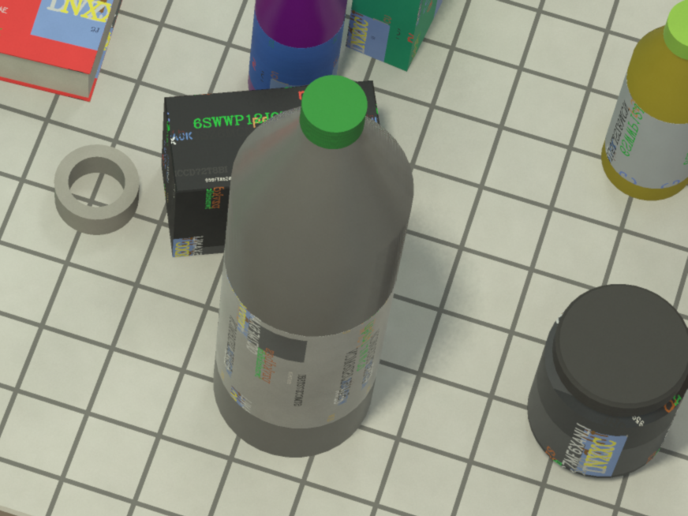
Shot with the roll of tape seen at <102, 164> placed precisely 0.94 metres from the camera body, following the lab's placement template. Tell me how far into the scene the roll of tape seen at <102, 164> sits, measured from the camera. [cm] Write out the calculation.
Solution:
Depth ≈ 94.0 cm (from the question)
There's nothing to calculate: the depth is 94.0 cm.
